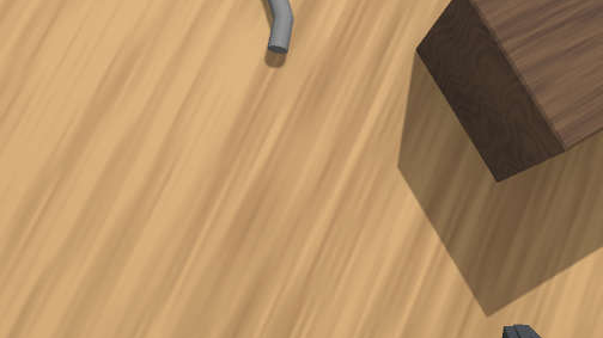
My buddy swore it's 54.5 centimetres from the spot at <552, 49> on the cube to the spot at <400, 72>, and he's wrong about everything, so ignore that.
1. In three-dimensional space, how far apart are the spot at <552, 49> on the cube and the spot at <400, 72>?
approximately 5.9 centimetres
